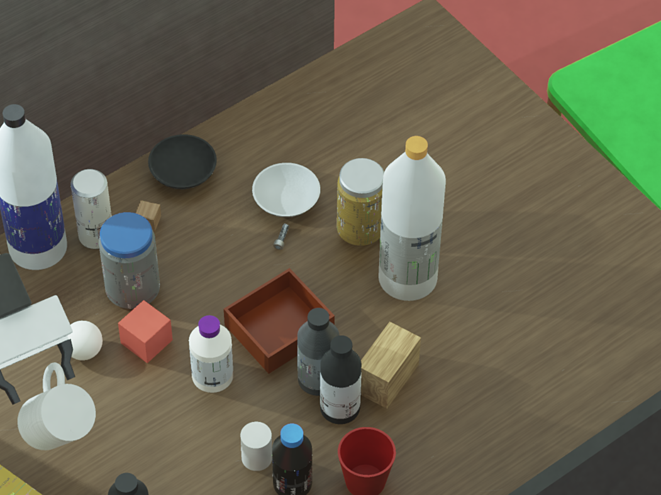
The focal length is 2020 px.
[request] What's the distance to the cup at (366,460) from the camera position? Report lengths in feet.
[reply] Measured from the camera, the cup at (366,460) is 9.2 feet away.
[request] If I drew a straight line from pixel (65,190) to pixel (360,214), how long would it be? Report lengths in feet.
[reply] A string stretched from pixel (65,190) to pixel (360,214) would measure 2.6 feet.
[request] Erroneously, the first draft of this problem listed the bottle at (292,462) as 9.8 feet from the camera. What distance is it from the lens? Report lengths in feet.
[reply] The bottle at (292,462) sits 8.9 feet from the camera.
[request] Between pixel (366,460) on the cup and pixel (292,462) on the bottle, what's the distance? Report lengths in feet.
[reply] Going straight from pixel (366,460) on the cup to pixel (292,462) on the bottle covers 0.5 feet.
